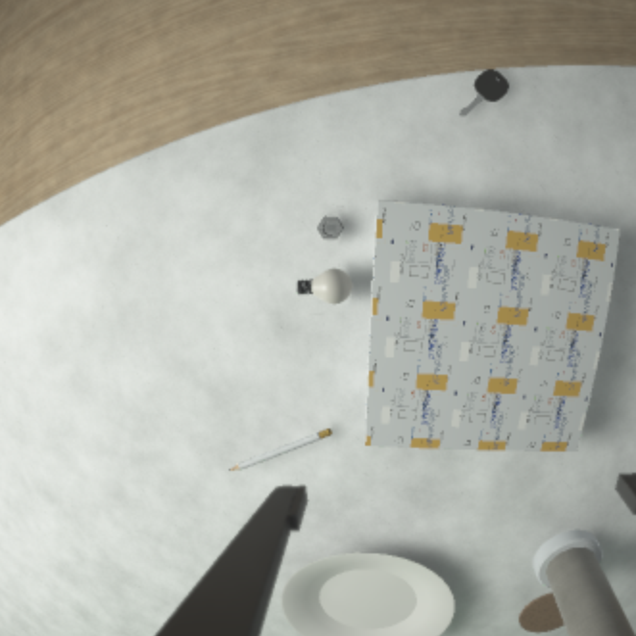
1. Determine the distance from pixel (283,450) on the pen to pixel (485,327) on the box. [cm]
23.4
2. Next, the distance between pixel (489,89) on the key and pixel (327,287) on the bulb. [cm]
22.3
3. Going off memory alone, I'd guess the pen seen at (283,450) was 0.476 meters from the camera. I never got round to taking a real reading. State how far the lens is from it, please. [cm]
44.3
